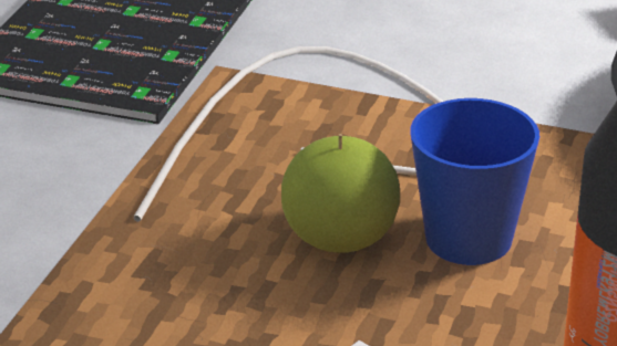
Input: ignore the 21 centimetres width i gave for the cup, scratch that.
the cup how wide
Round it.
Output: 7 centimetres.
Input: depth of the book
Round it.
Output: 122 centimetres.
